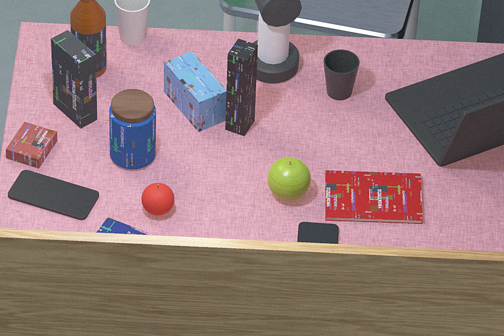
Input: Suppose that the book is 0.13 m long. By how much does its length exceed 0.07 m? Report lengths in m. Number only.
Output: 0.06
